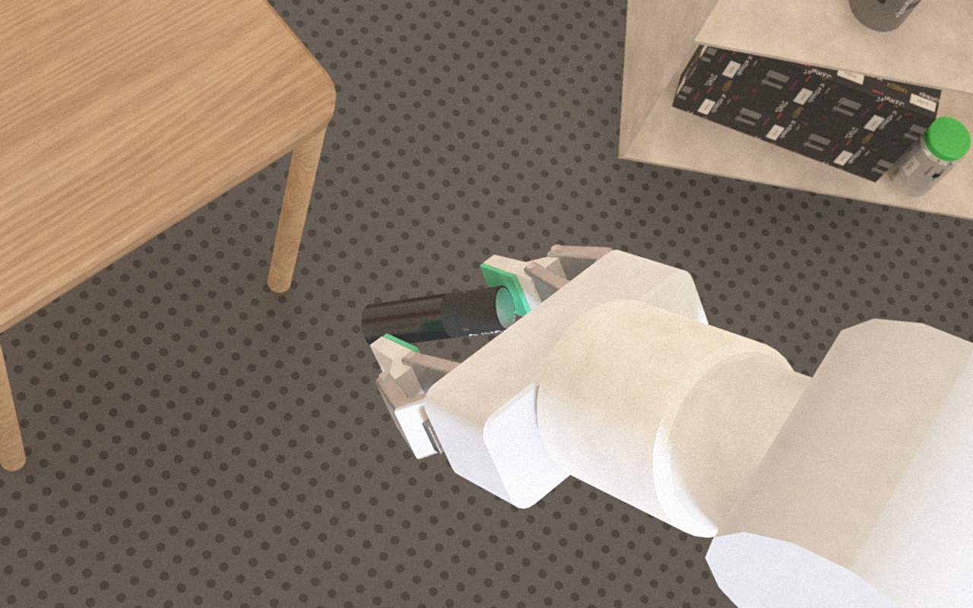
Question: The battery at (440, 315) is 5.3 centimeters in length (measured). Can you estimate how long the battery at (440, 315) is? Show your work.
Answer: True size: about 5.3 cm (given)
Answer: 5.3 cm
